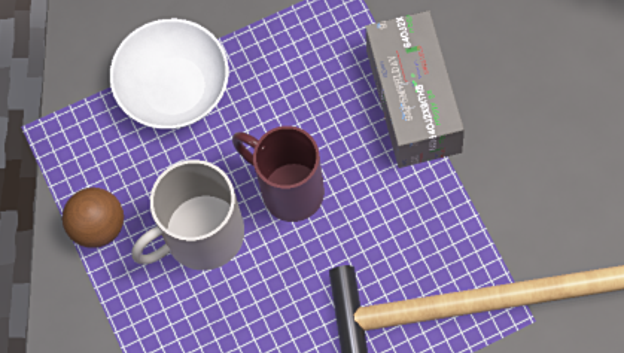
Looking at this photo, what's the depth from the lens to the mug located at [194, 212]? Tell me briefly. 6 ft from the camera.
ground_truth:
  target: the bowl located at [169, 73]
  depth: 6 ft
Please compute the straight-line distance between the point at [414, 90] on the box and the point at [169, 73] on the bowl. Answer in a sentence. I get 1 ft.
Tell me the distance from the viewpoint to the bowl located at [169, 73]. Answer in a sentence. That's 6 ft.
